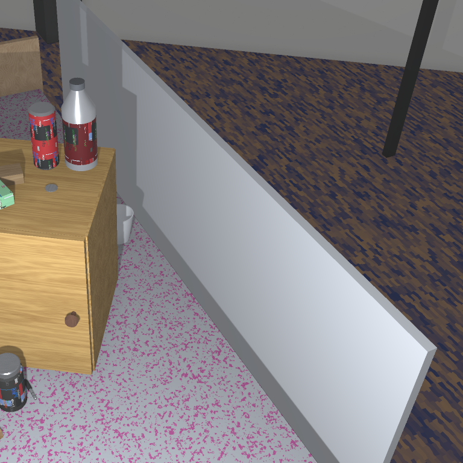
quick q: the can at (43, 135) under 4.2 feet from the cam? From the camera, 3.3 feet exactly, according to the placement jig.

yes

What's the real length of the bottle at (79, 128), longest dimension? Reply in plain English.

0.5 feet end to end.

